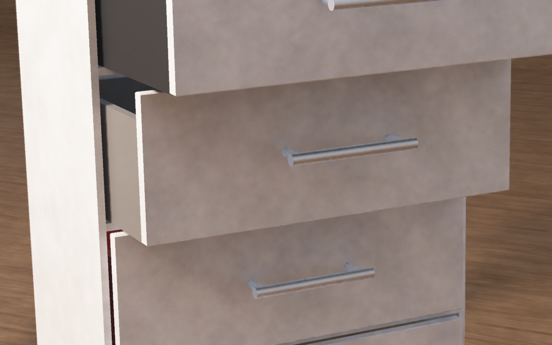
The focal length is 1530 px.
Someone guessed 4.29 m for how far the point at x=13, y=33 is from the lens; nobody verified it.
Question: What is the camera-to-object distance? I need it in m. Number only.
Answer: 5.5

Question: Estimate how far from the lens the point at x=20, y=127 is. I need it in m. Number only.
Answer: 3.91

